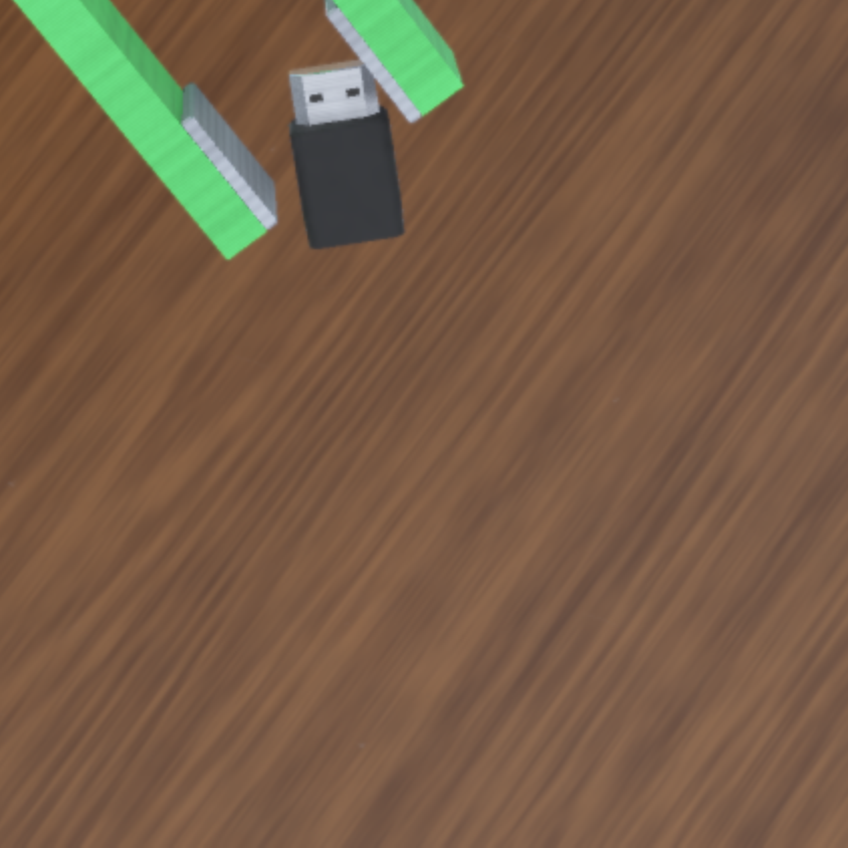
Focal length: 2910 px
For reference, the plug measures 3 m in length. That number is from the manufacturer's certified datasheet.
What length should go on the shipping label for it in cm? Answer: I think there's been a mix-up: it looks like 3 centimeters, not 3 m.
